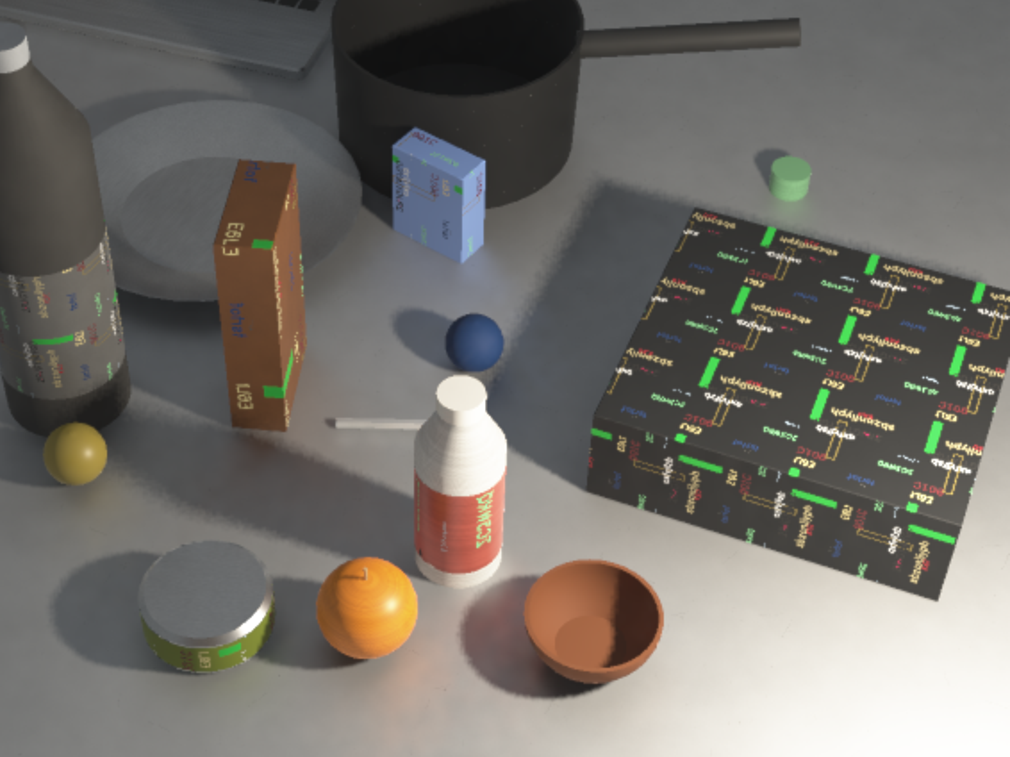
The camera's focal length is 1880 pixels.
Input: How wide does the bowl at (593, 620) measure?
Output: I'd estimate 86 millimetres.
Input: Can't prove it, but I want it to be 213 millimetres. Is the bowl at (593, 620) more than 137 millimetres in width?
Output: no
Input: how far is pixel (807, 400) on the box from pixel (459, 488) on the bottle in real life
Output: About 251 millimetres apart.
